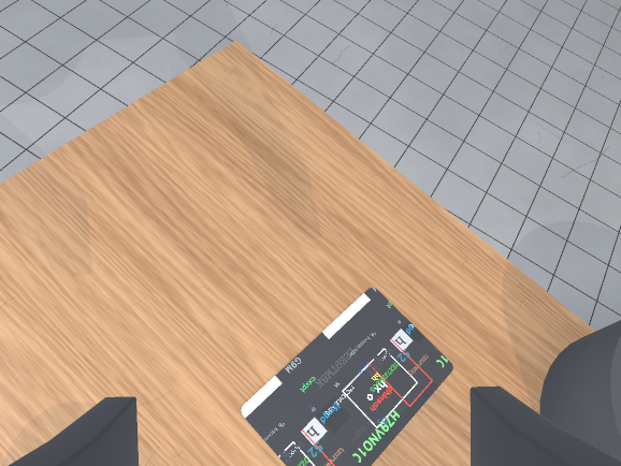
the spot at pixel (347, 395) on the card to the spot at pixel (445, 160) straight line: 14.9 cm
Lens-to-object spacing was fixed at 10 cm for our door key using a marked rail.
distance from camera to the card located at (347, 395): 22.2 cm
